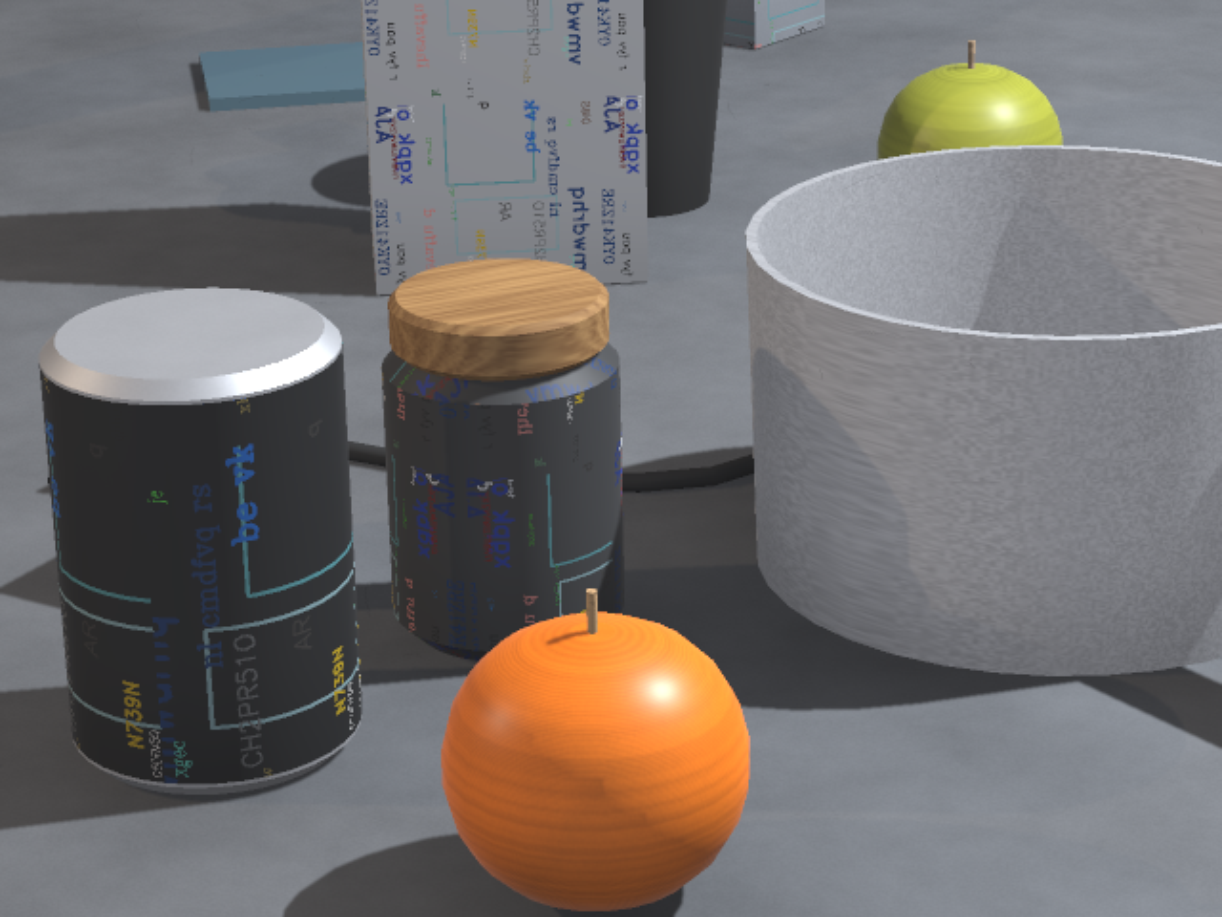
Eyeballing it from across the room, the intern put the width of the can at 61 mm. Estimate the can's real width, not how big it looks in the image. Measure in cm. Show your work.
Distance from the camera ~ 84.3 cm
Opposite edges: (57, 553), (351, 529)
Size in pixels = sqrt((351 - 57)**2 + (553 - 529)**2) = 295 px
Focal length ~ 3410 px
Real size = distance from the camera * size in pixels / focal length = 84.3 * 295 / 3410 = 7.3 cm
